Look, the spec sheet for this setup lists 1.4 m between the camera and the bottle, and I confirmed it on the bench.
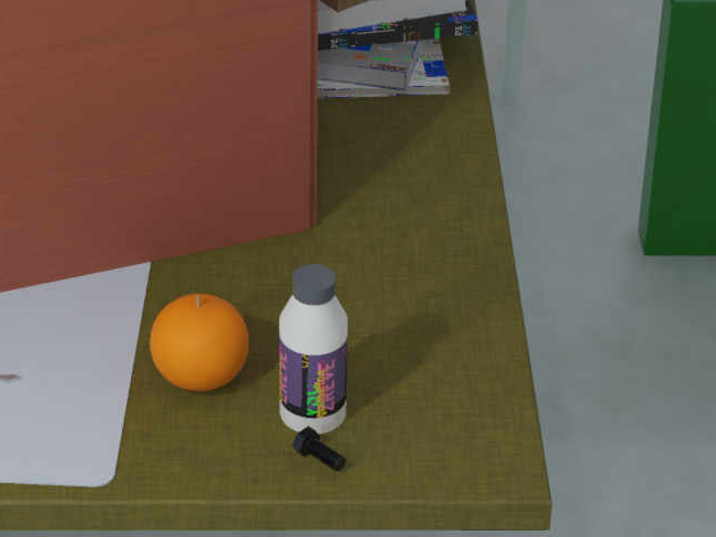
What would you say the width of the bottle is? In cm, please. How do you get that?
Distance from the camera ≈ 140.0 cm (given)
Edge pixels: (279, 348), (347, 348)
Apparent span = 347 - 279 = 68 px
Focal length ≈ 2240 px
Actual span = distance from the camera × apparent span / focal length = 140.0 × 68 / 2240 = 4.2 cm
